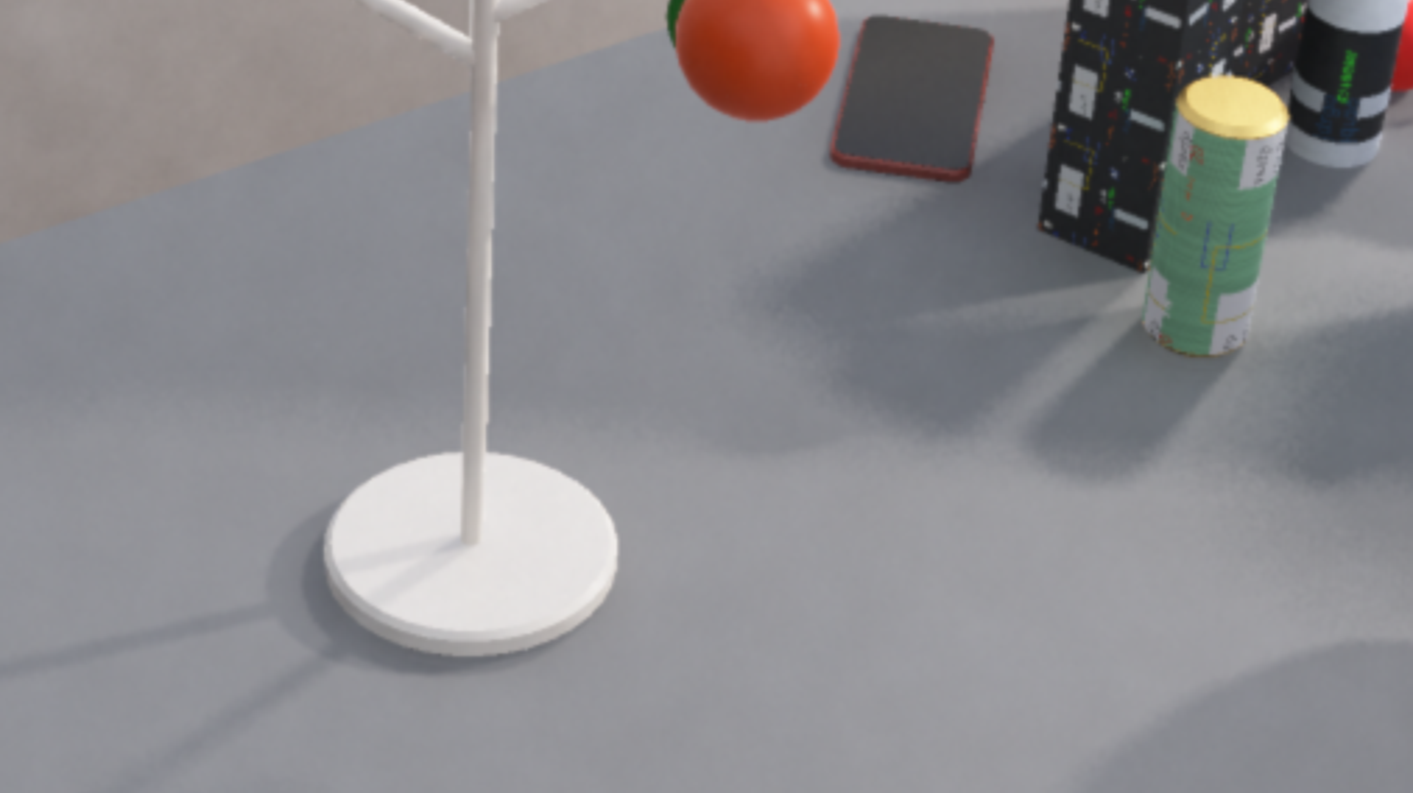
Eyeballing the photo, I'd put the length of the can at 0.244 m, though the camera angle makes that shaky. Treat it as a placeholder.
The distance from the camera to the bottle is 1.62 m.
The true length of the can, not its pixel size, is 0.14 m.
